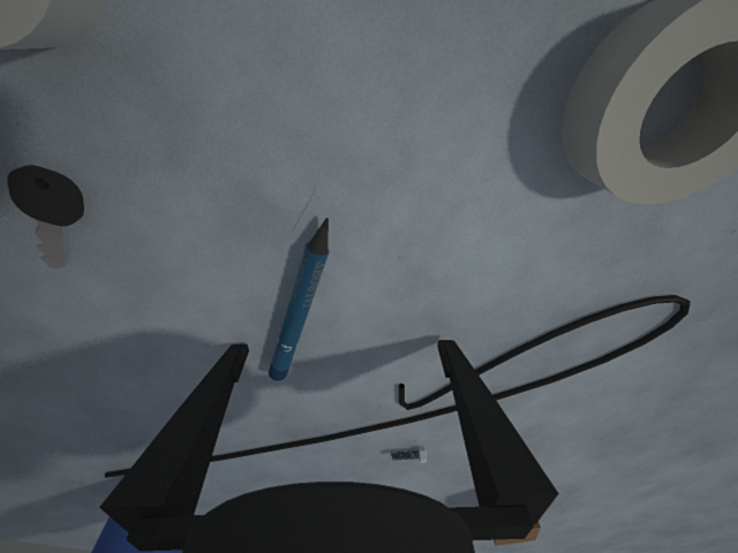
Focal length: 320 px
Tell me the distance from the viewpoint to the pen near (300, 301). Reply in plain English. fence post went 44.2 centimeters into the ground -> Measured from the camera, the pen near (300, 301) is 13.5 centimeters away.
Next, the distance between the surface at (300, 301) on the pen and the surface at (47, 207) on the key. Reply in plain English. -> As the crow flies, the surface at (300, 301) on the pen to the surface at (47, 207) on the key is 9.2 centimeters.
